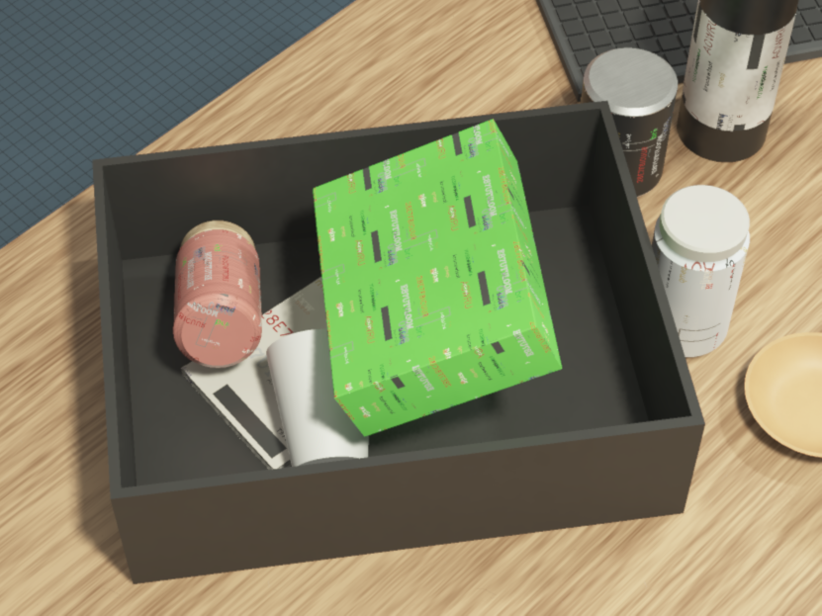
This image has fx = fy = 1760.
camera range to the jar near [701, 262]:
127 centimeters
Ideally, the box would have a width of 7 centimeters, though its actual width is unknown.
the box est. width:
15 centimeters
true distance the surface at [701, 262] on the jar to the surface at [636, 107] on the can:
16 centimeters
